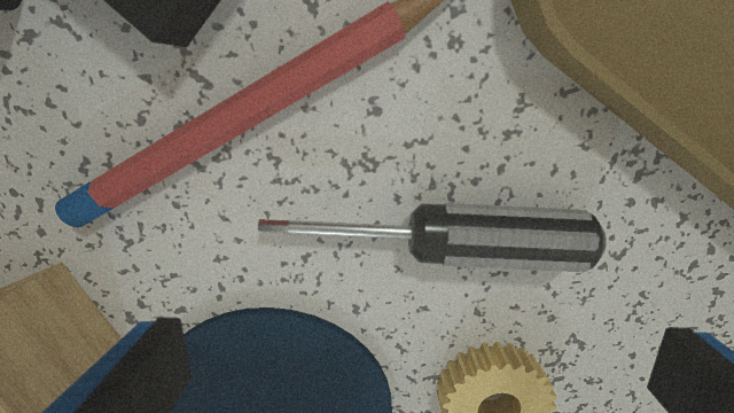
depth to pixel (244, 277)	14 cm.
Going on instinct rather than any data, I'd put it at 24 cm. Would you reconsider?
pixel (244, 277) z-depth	14 cm.
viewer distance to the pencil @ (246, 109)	11 cm.
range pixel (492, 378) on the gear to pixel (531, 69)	11 cm.
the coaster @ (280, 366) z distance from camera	15 cm.
